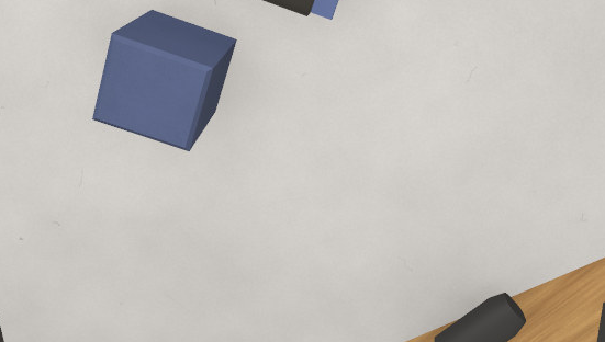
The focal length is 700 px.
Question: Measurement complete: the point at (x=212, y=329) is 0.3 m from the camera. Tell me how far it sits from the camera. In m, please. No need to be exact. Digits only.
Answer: 0.3

